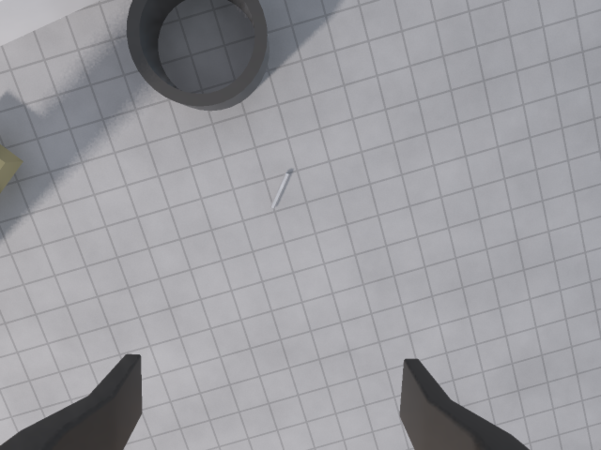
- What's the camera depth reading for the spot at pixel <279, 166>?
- 15 in
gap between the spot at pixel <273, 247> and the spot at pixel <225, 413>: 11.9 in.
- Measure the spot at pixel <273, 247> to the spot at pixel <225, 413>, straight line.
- 11.9 in
